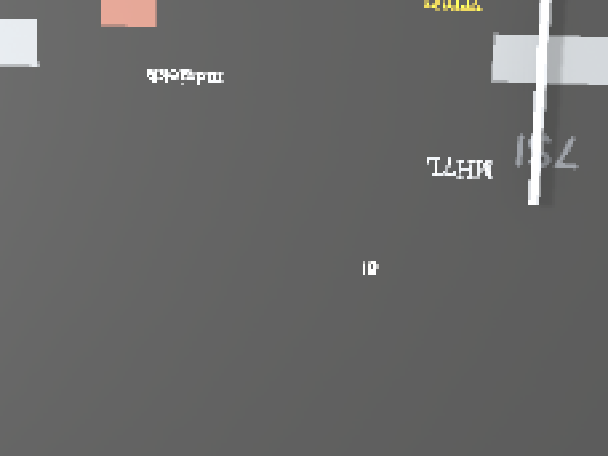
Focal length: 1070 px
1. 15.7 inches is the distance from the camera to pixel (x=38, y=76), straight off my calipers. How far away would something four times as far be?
62.8 inches.
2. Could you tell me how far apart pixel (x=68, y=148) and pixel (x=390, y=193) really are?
4.9 inches.
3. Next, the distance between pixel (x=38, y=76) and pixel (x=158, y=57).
1.8 inches.
